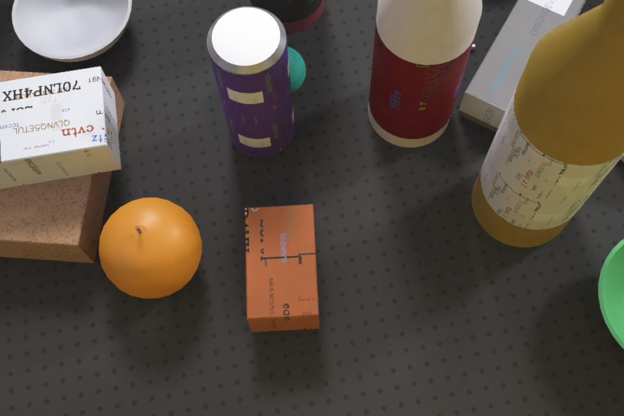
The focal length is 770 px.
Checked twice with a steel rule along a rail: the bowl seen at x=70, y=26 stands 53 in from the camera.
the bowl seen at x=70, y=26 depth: 53 in.
